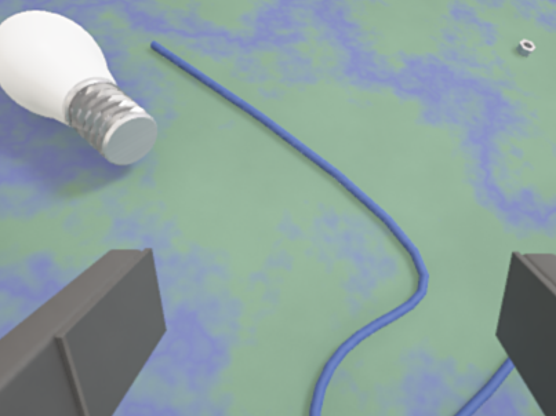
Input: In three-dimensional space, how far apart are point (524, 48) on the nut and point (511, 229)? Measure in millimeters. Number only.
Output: 142
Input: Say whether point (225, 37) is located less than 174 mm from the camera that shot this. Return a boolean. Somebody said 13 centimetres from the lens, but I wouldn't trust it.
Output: false
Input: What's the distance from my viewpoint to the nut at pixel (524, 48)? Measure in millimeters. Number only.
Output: 266
